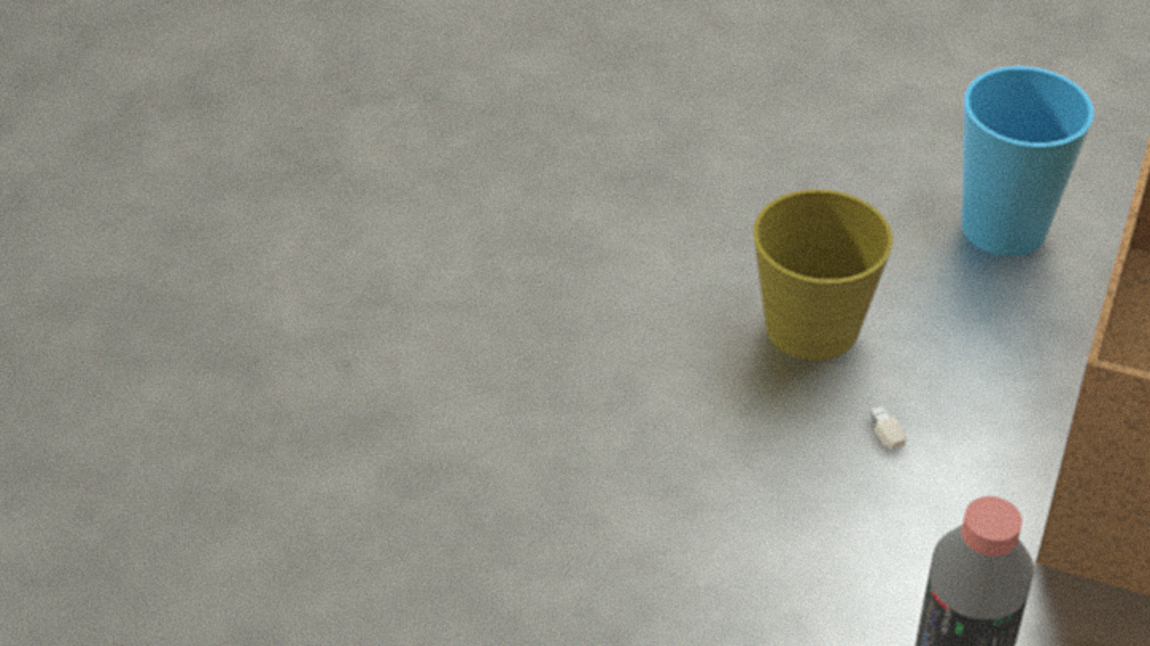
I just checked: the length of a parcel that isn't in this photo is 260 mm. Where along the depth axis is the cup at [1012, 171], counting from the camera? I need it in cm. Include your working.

Physical span ~ 12.7 cm
Endpoints: (1025, 254), (1030, 68)
Span in pixels = sqrt((1030 - 1025)**2 + (254 - 68)**2) = 186 px
Focal length ~ 1960 px
Distance = focal length * physical span / span in pixels = 1960 * 12.7 / 186 = 133.8 cm
